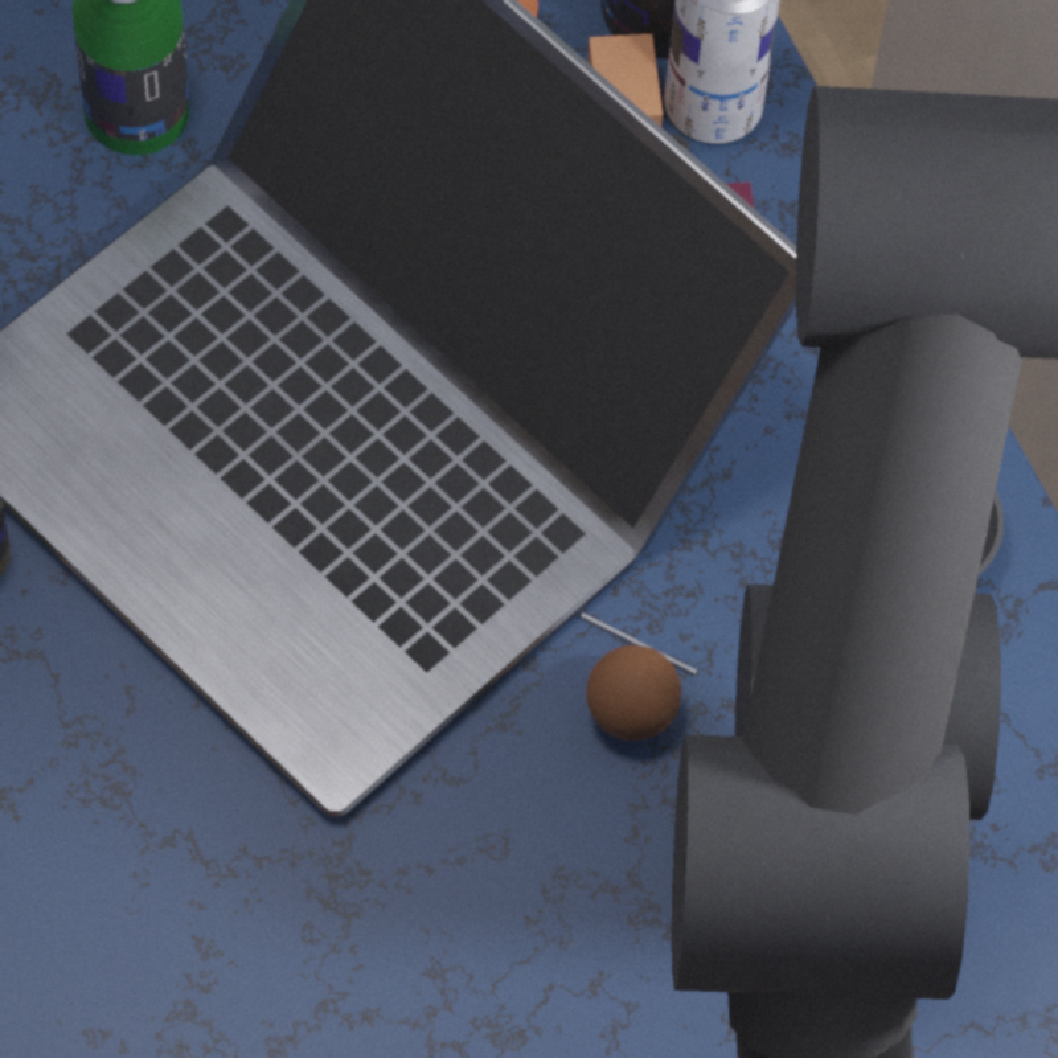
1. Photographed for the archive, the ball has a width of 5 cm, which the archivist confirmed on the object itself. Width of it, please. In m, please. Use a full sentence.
Edge to edge, the ball spans 0.05 m.
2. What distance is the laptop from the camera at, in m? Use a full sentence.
The depth of the laptop is 2.28 m.
